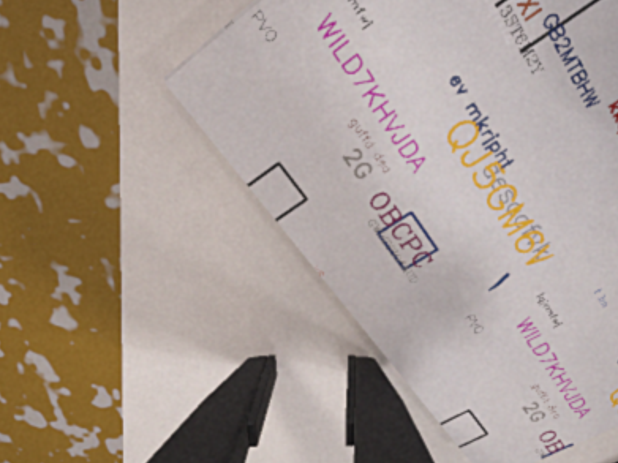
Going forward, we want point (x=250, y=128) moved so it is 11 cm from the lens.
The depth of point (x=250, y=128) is 8 cm.
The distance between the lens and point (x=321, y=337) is 10.6 cm.
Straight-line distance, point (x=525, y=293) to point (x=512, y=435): 4 cm.
